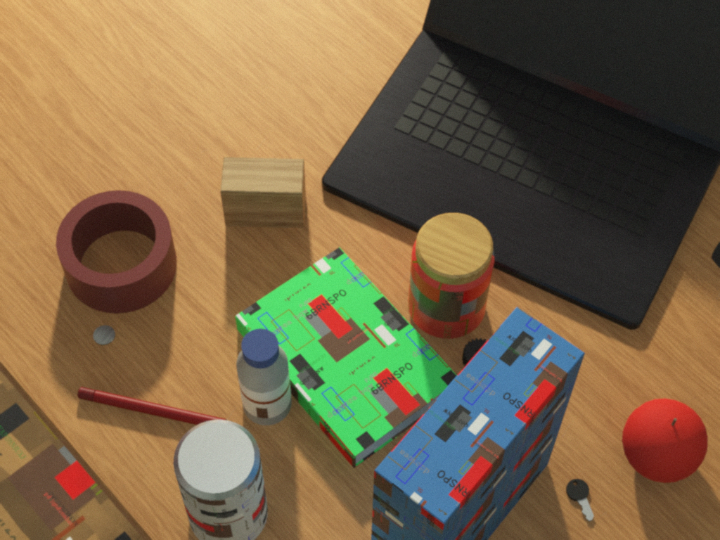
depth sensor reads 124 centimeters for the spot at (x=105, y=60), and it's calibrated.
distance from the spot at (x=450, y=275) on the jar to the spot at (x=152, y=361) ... 26 centimeters
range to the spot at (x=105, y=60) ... 124 centimeters
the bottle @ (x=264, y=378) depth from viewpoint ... 99 centimeters
